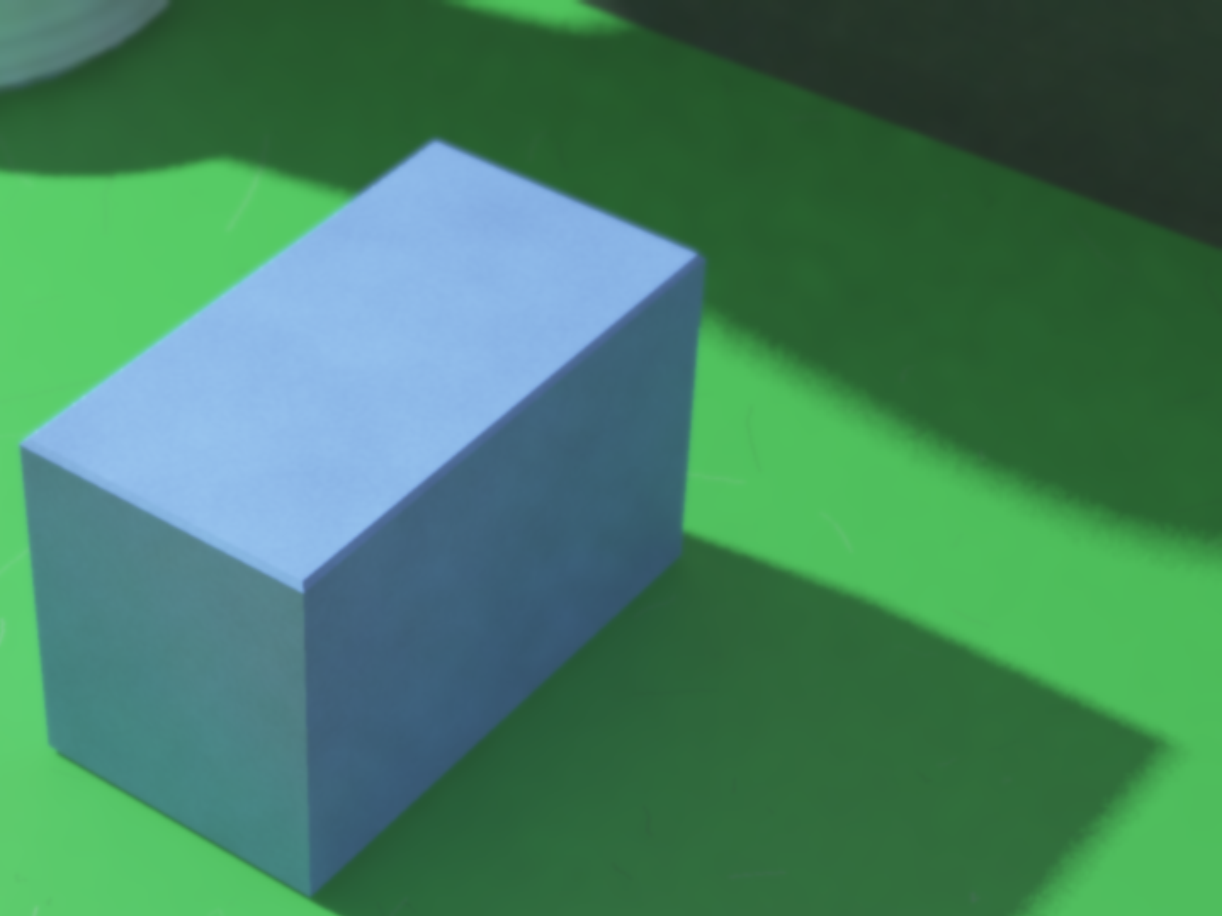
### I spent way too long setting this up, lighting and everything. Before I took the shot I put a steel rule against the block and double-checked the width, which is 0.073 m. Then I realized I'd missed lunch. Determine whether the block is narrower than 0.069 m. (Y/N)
N

